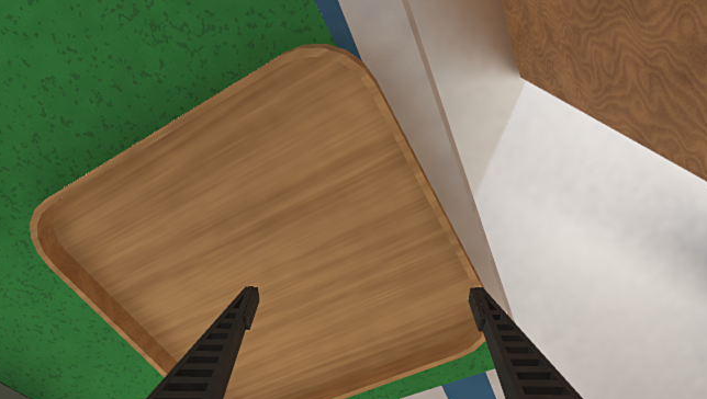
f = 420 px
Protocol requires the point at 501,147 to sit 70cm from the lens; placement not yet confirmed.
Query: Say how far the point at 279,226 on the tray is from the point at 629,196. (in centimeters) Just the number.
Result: 110.1
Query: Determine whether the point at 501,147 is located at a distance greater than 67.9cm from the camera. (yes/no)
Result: Yes
